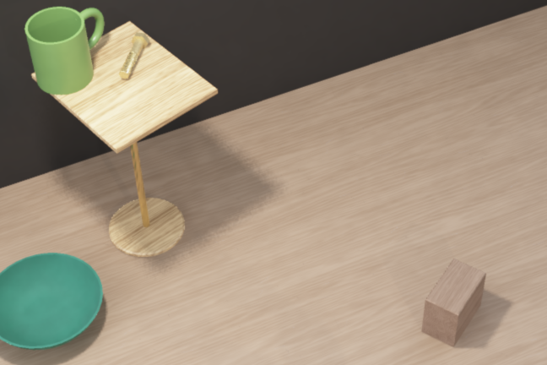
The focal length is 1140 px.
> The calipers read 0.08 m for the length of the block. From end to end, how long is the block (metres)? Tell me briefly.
0.08 m.
